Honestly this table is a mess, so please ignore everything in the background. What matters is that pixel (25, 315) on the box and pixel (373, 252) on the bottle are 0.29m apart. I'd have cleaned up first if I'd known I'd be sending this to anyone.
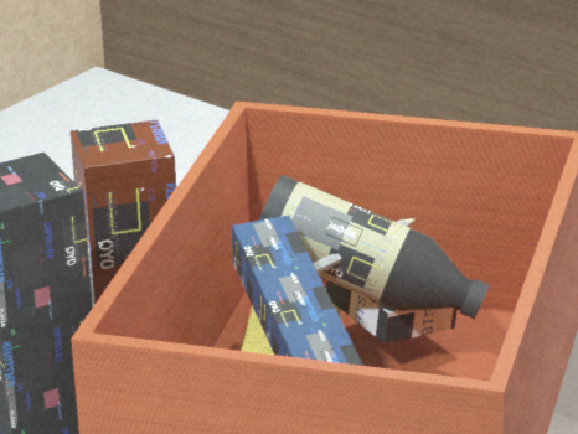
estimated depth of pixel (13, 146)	2.09m
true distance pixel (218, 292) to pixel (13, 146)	0.44m
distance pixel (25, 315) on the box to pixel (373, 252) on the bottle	0.29m
